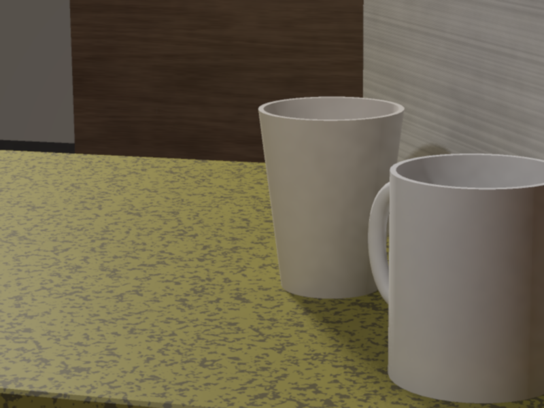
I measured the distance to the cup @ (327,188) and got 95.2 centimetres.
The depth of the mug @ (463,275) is 78 centimetres.
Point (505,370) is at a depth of 79 centimetres.
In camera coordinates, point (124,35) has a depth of 166.3 centimetres.
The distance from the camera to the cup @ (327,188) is 95.2 centimetres.
